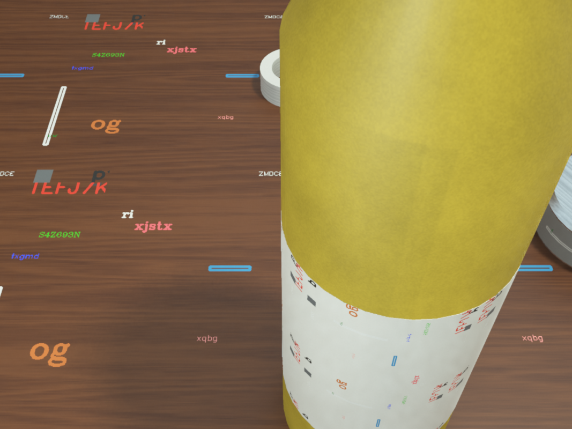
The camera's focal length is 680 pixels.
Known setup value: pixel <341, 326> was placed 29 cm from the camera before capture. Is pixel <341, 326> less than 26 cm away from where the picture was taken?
no

